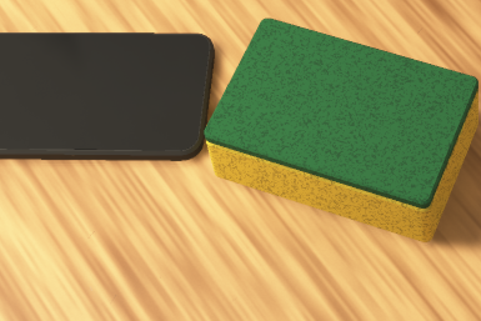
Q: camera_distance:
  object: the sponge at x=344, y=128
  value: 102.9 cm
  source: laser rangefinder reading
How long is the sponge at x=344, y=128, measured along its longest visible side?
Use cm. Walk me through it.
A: Distance ≈ 102.9 cm (as stated)
Opposite edges: (226, 89), (461, 163)
Span in the image = √((461 − 226)² + (163 − 89)²) = 246 px
Focal length ≈ 1570 px
Actual span = distance × span in the image / focal length = 102.9 × 246 / 1570 = 16.1 cm
